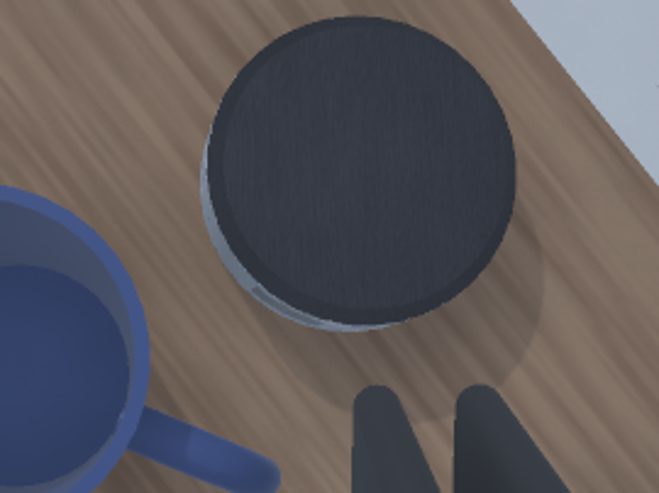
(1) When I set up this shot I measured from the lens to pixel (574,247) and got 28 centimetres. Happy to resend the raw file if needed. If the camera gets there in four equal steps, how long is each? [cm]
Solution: 7 cm
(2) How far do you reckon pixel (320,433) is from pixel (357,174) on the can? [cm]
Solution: 5.9 cm
